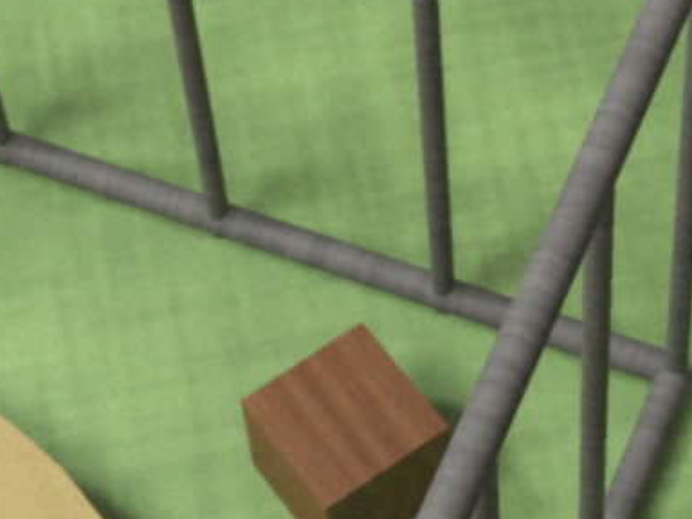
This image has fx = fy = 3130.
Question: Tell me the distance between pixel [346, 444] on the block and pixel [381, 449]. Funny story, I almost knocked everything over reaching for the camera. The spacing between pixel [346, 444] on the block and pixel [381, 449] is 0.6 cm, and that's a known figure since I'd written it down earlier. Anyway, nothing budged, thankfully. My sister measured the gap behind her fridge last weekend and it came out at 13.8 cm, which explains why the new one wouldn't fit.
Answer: 0.6 cm.

